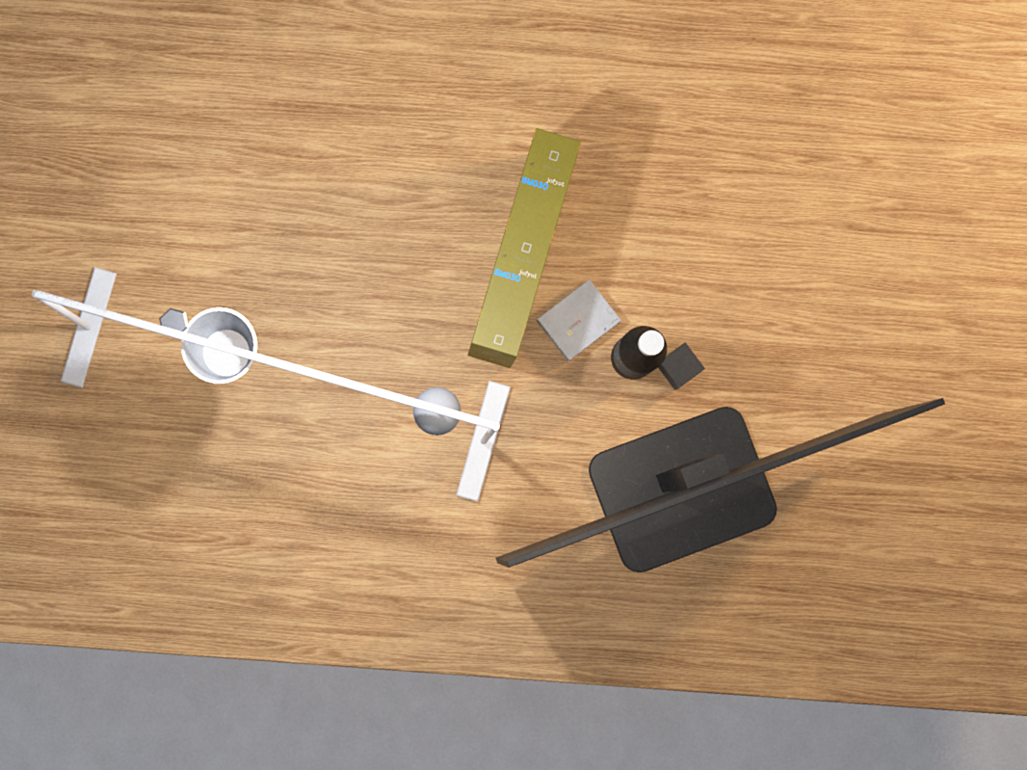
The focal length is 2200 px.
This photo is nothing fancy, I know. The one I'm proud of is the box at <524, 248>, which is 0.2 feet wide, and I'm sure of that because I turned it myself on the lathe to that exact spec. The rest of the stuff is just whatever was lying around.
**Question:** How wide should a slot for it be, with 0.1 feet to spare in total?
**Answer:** 0.3 feet

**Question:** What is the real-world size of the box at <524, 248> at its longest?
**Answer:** 1 foot

